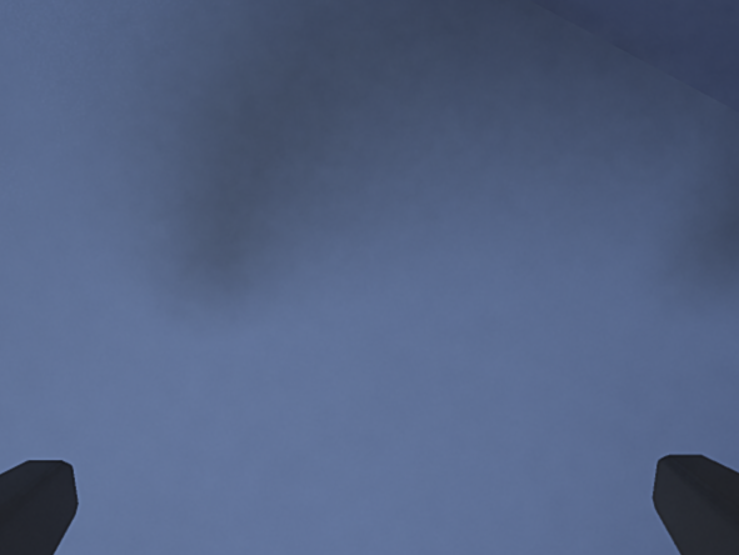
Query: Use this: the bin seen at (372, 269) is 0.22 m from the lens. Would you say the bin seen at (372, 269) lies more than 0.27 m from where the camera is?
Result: No.
